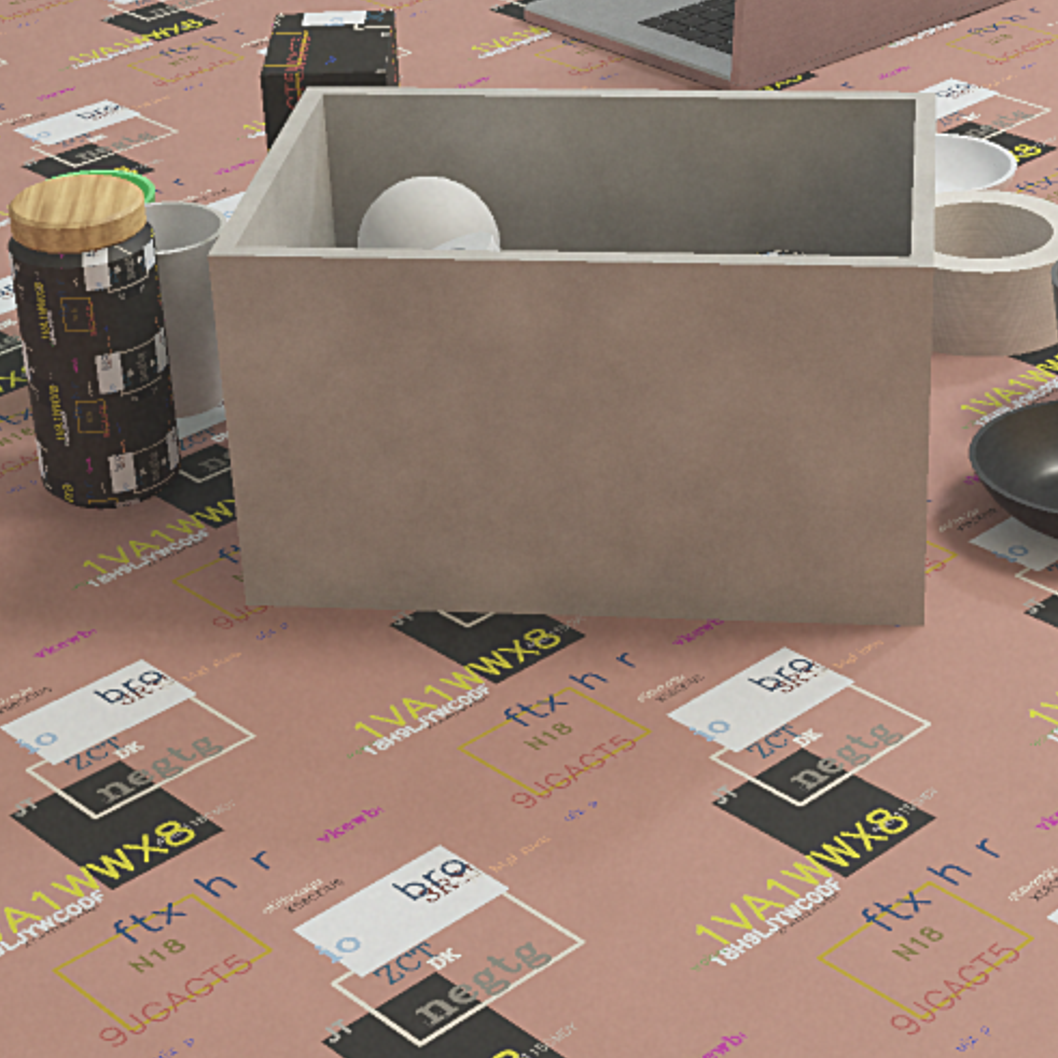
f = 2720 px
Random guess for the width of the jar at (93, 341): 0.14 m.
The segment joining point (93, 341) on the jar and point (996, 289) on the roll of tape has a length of 0.46 m.
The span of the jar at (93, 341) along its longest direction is 0.16 m.
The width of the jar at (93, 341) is 0.06 m.
